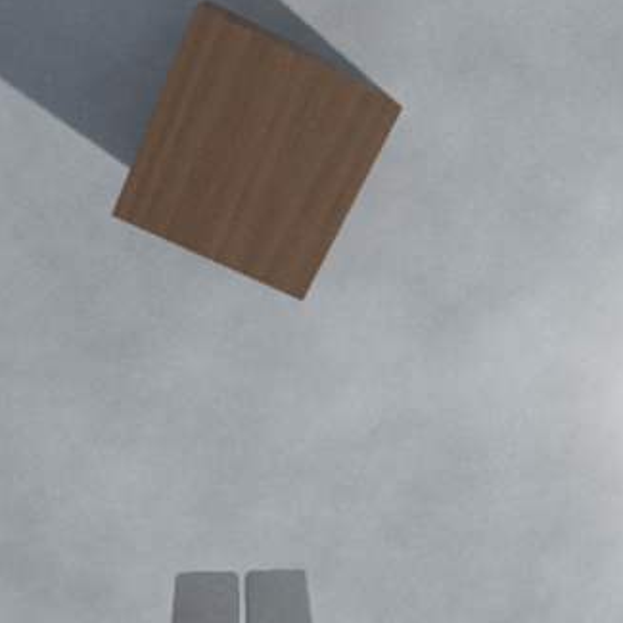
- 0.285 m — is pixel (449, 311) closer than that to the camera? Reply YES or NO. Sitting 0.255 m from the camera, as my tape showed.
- YES.
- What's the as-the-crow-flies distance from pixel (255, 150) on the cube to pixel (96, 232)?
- I get 0.07 m.
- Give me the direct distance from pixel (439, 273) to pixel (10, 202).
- Straight line: 0.118 m.
